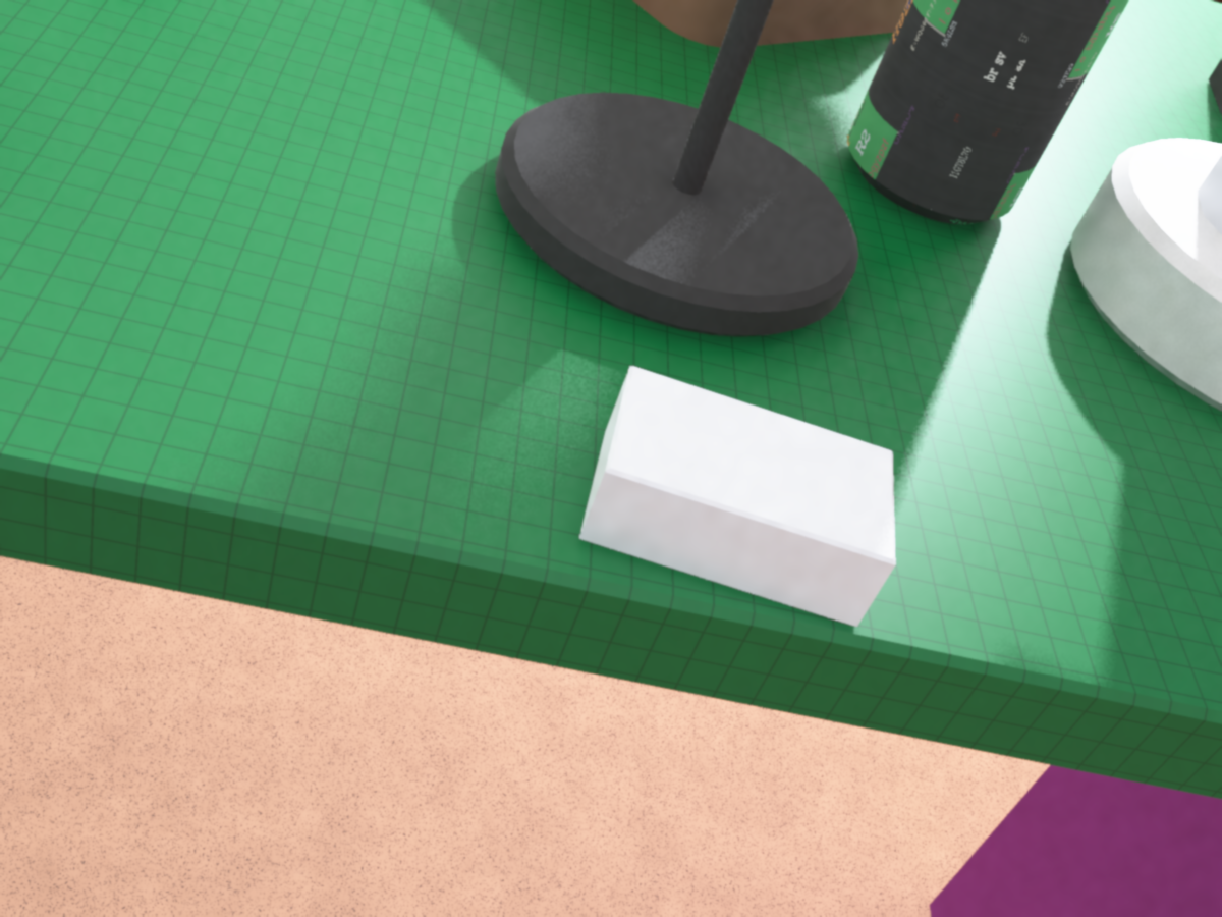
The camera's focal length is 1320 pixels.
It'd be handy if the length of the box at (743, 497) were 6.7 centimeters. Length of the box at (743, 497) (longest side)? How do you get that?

Distance ~ 27.9 cm
Edges: (601, 451), (894, 544)
Apparent span = sqrt((894 - 601)**2 + (544 - 451)**2) = 307 px
Real span = distance * apparent span / focal length = 27.9 * 307 / 1320 = 6.5 cm
